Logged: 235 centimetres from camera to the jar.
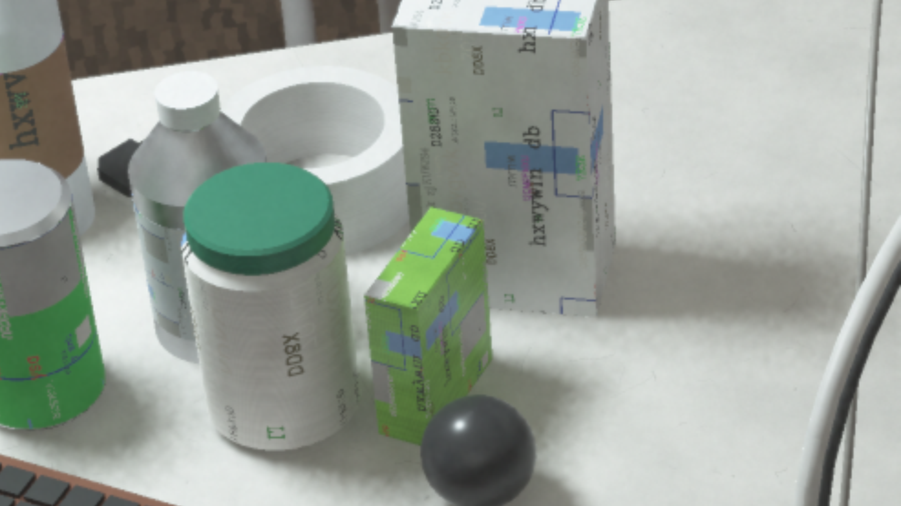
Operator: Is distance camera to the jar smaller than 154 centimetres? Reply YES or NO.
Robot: NO
